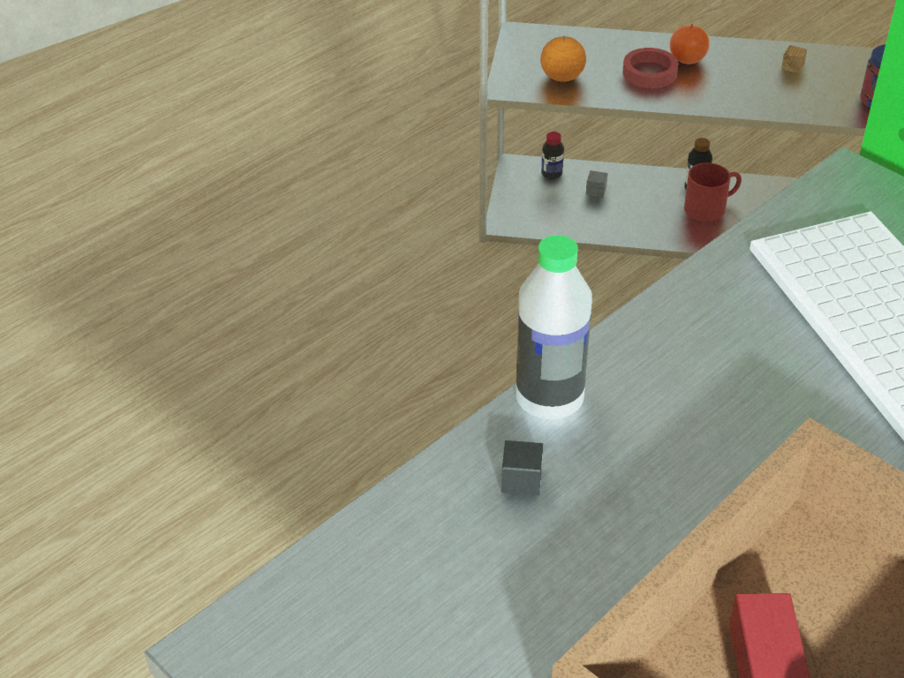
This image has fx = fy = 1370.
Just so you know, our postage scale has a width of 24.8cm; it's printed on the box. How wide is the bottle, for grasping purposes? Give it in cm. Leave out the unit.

5.6

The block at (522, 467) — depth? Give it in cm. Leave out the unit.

106.9

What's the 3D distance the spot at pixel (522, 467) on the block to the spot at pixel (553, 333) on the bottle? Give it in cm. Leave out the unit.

10.8

